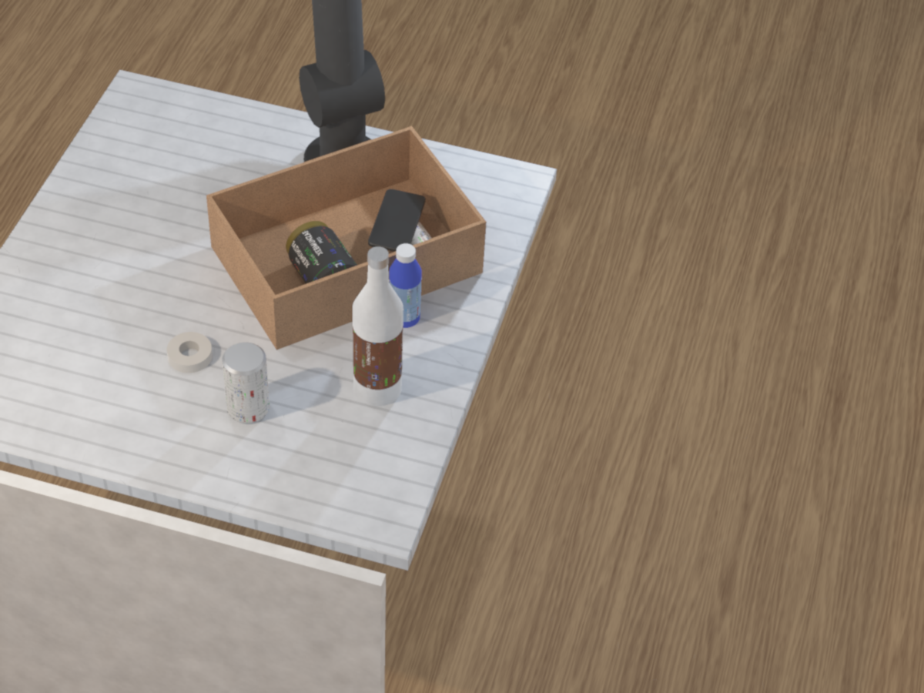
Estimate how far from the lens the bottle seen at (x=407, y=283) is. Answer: Estimated at 2.76 m.
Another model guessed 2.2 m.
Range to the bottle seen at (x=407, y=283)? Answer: Estimated at 2.76 m.
